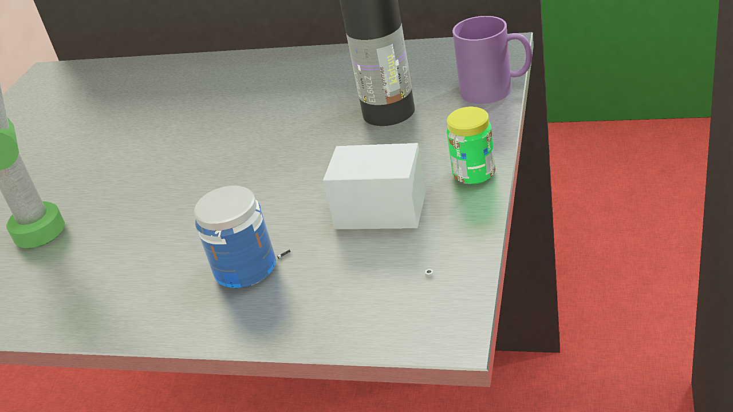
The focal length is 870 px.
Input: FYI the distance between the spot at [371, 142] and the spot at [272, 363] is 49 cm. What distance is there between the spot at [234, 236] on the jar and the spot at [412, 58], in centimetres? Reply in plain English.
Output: As the crow flies, the spot at [234, 236] on the jar to the spot at [412, 58] is 66.3cm.
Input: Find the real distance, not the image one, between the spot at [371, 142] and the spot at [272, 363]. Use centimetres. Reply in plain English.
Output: In the real scene, the spot at [371, 142] and the spot at [272, 363] are separated by 49cm, point to point.
